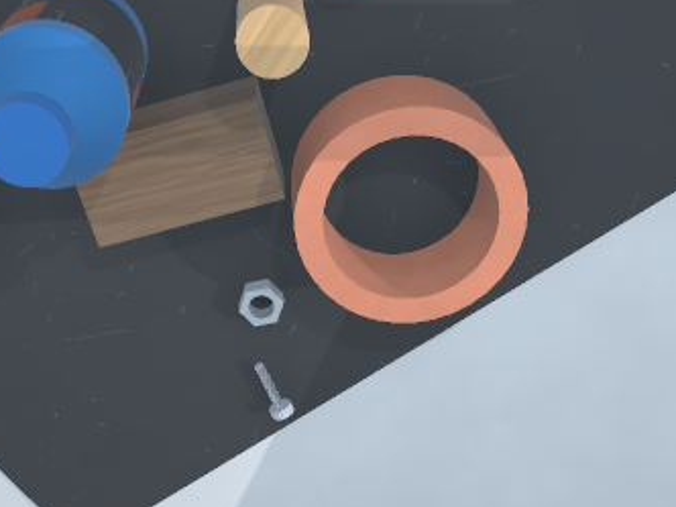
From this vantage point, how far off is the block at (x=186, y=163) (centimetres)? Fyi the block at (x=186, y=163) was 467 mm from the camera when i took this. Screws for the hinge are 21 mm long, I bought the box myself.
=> 46.7 cm
